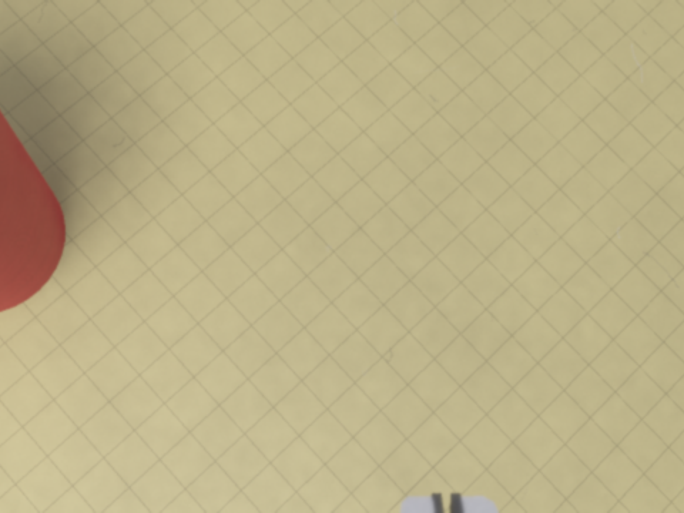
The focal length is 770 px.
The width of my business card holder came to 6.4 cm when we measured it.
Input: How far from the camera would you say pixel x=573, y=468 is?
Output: 29.7 cm.
